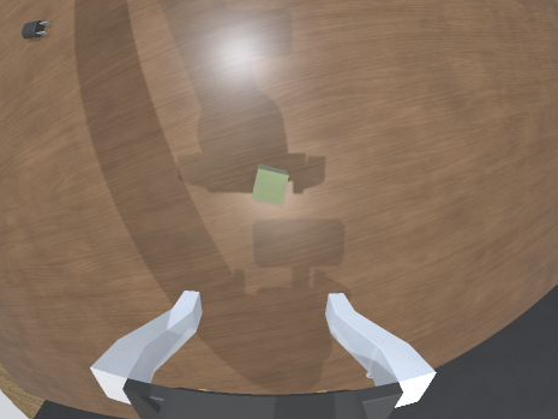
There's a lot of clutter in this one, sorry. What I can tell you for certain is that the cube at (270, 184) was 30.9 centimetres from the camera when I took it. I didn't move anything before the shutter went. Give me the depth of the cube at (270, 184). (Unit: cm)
30.9 cm

